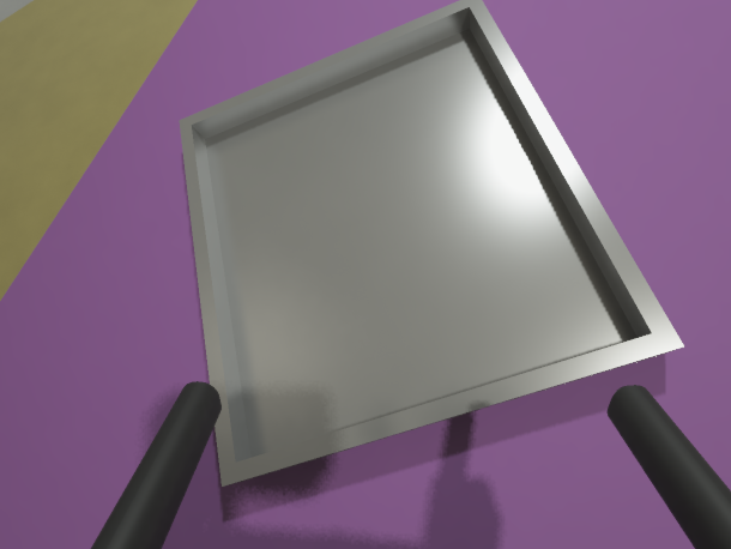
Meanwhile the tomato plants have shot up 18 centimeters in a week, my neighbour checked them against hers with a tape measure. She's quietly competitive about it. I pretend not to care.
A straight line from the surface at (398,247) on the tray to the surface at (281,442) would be 10 centimeters long.
